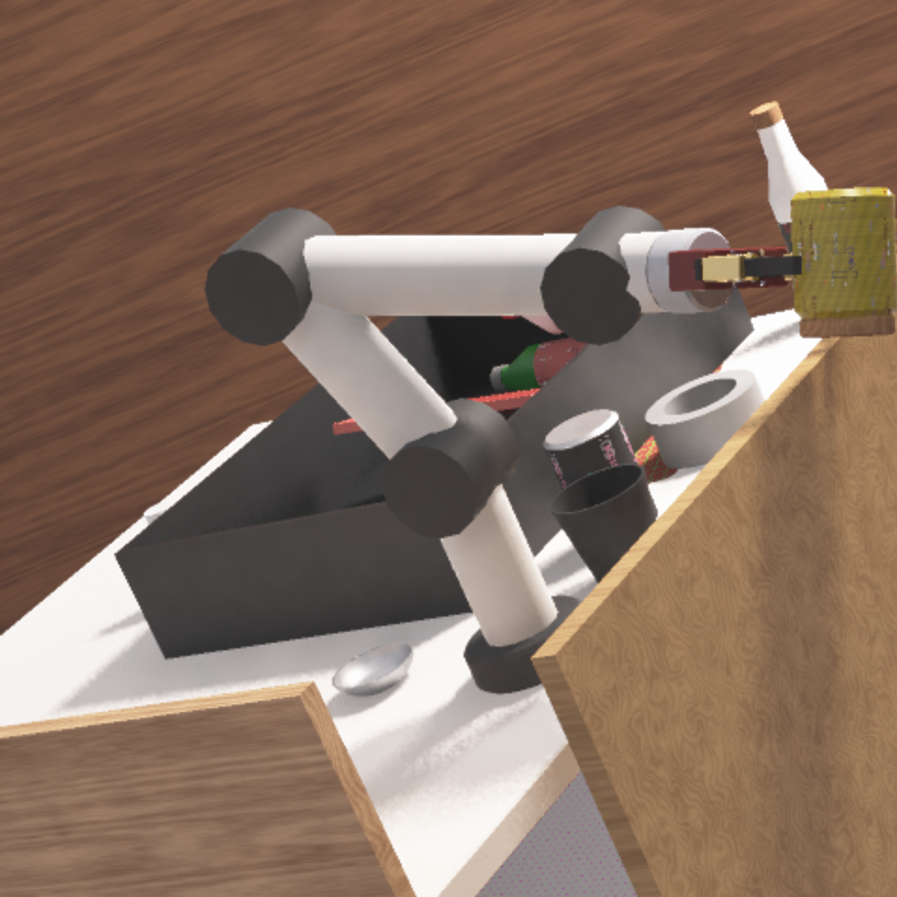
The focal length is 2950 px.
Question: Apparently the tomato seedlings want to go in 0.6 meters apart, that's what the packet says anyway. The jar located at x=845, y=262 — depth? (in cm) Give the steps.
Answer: Actual span: about 7.1 cm
Endpoints: (802, 264), (895, 260)
Span in pixels = sqrt((895 - 802)^2 + (264 - 260)^2) = 93 px
Distance from the camera = focal length * actual span / span in pixels = 2950 * 7.1 / 93 = 225.2 cm
